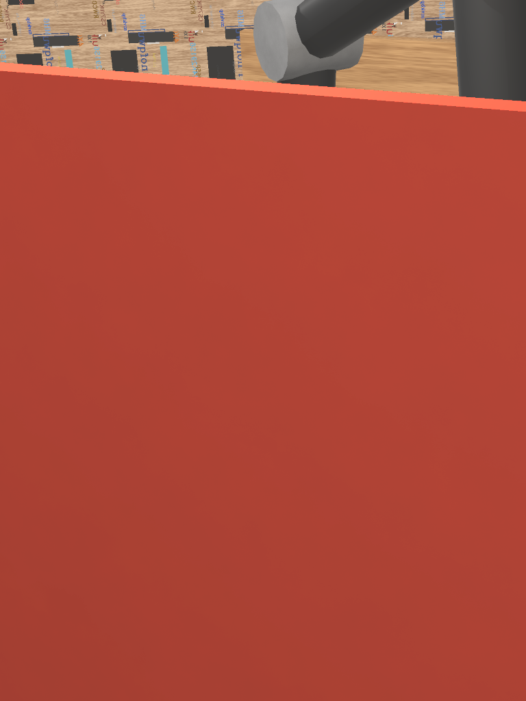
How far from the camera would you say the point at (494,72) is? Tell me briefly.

About 1.23 m from the camera.

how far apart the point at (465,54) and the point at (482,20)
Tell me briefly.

About 0.038 m.

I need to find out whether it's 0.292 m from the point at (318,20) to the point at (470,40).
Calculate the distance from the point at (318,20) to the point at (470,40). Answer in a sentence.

The distance is about 0.309 m.

